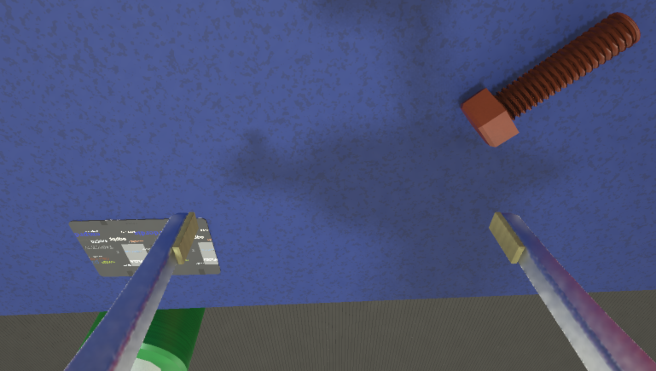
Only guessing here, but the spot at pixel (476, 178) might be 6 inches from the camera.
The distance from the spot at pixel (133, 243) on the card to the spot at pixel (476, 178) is 8.7 inches.
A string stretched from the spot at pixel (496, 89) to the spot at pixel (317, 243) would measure 5.4 inches.
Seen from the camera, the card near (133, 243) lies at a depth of 8.5 inches.
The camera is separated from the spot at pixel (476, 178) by 7.7 inches.
